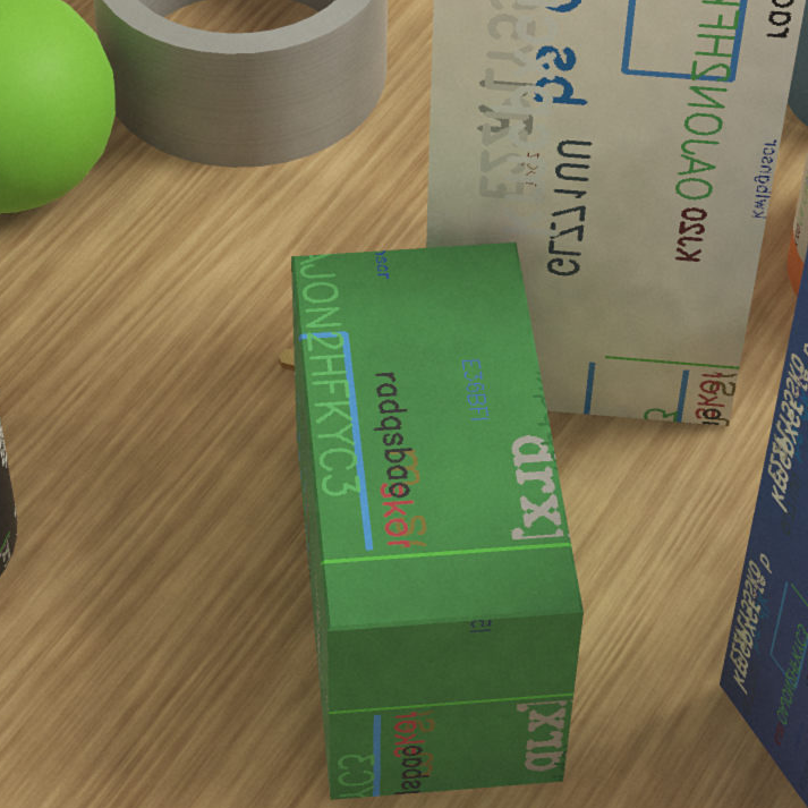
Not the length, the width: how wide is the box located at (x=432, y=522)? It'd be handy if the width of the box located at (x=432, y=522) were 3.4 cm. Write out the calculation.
Distance ~ 59.2 cm
Endpoints: (305, 530), (563, 506)
Size in the image = sqrt((563 - 305)**2 + (530 - 506)**2) = 259 px
Focal length ~ 2420 px
True size = distance * size in the image / focal length = 59.2 * 259 / 2420 = 6.3 cm
